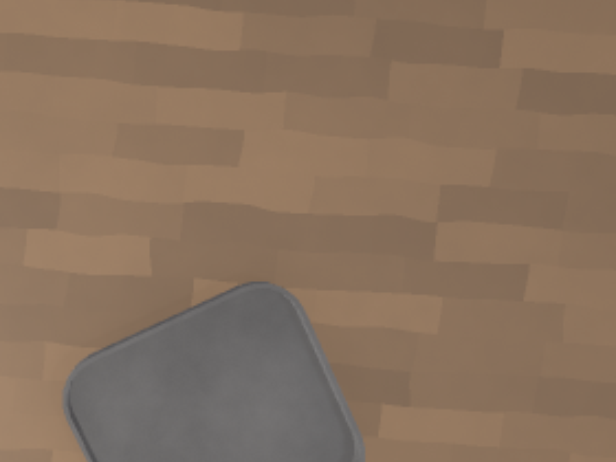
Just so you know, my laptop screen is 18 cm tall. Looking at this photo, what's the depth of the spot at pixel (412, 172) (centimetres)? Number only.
41.3
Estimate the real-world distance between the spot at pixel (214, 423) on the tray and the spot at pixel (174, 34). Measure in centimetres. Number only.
23.9
